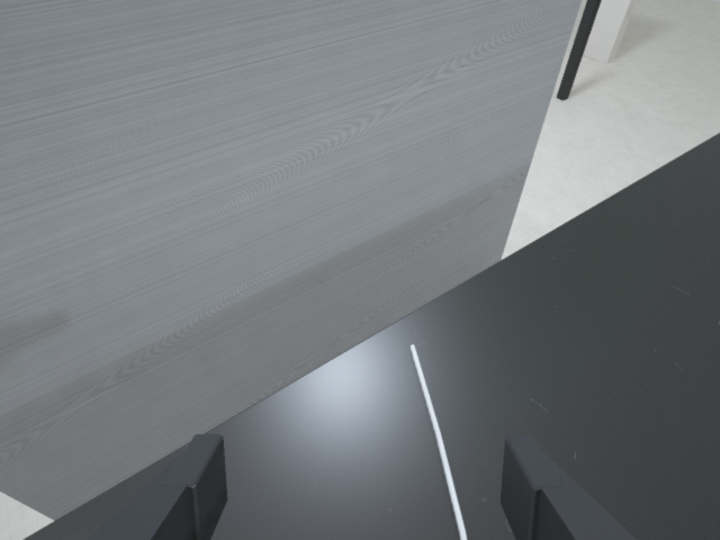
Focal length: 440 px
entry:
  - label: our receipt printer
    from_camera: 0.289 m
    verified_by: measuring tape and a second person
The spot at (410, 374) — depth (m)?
about 0.349 m

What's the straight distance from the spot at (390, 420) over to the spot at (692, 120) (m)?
about 2.493 m

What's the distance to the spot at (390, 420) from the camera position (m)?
about 0.322 m

